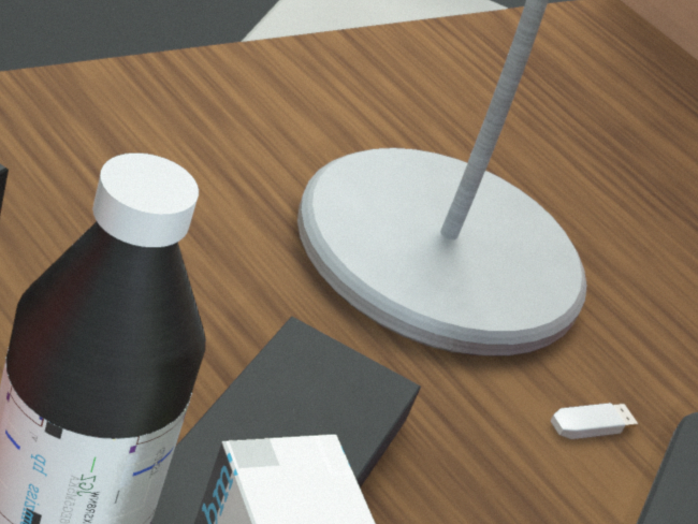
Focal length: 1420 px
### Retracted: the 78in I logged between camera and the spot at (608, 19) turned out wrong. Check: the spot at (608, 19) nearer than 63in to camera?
Yes

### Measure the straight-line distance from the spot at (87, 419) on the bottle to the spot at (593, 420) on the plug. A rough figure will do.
13in

